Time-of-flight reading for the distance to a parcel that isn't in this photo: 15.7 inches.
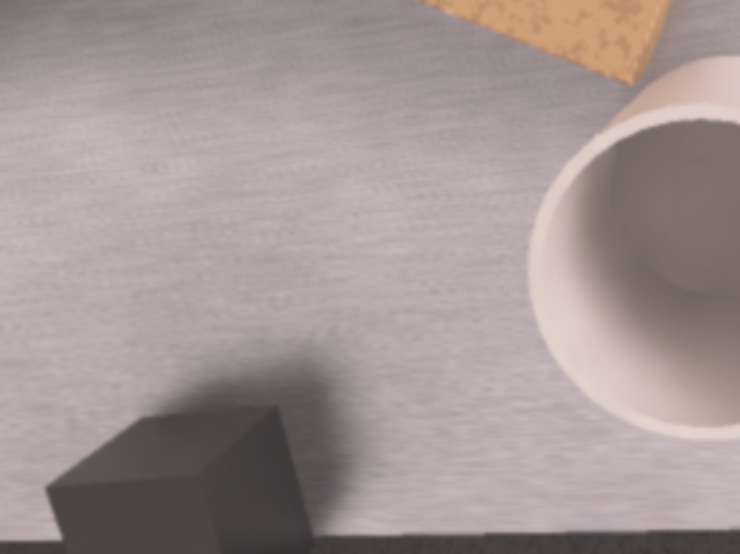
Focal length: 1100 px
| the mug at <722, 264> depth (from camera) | 12.5 inches. |
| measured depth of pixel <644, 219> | 12.7 inches. |
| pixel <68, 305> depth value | 16.3 inches. |
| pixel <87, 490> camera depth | 14.2 inches. |
